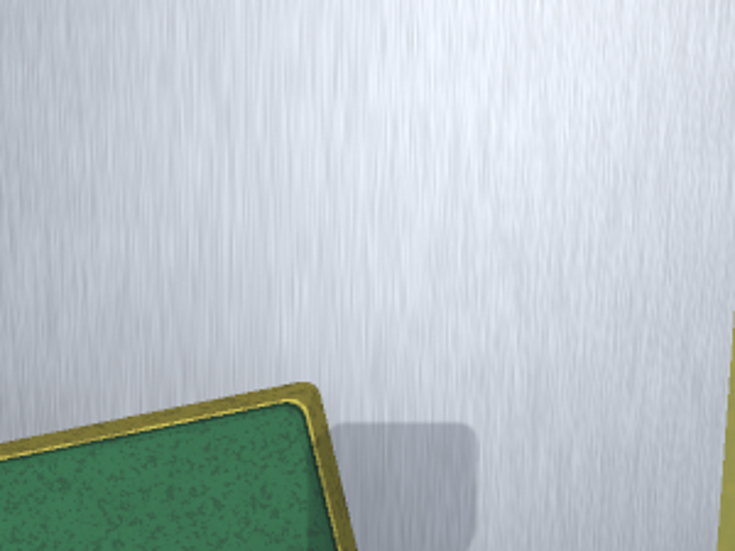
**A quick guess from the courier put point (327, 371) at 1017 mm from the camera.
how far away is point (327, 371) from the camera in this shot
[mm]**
230

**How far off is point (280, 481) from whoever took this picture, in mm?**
205

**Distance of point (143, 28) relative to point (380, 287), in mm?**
72

